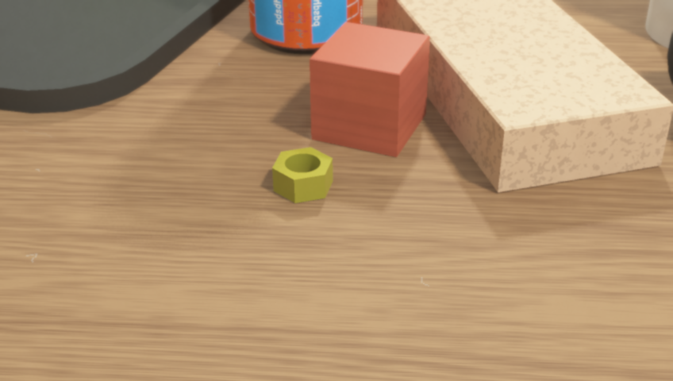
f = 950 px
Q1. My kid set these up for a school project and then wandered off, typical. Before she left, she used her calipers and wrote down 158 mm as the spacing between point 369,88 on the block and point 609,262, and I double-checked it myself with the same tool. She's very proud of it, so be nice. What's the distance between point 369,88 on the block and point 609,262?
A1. 158 mm.

